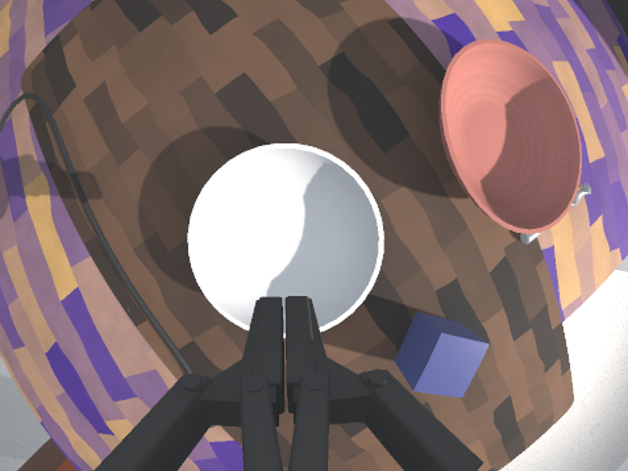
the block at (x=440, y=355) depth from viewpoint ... 0.158 m
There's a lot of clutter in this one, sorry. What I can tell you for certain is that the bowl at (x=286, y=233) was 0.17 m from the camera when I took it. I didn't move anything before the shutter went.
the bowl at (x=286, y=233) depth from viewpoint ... 0.17 m
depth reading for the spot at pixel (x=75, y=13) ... 0.148 m
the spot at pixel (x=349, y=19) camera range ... 0.164 m
